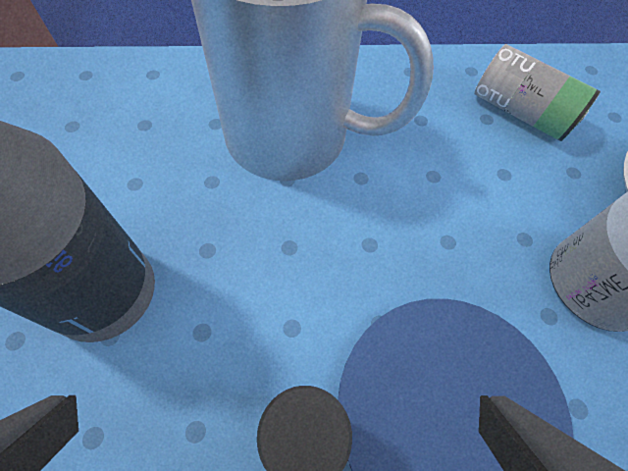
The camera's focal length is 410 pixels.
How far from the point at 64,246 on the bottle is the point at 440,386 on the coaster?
about 16.1 cm
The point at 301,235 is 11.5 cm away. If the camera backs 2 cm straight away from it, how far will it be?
13.5 cm
